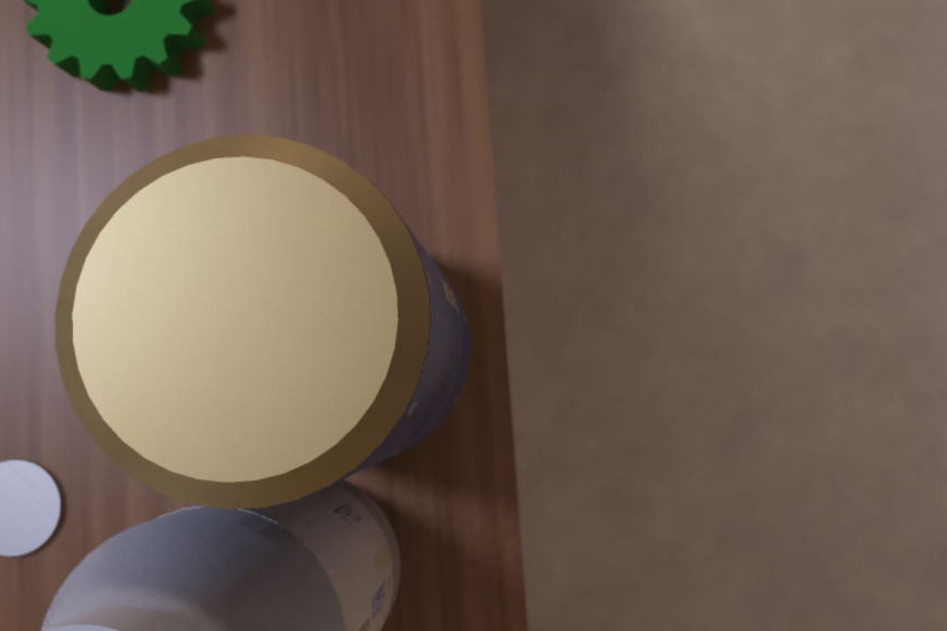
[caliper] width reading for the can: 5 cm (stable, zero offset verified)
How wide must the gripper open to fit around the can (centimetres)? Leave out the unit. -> 5
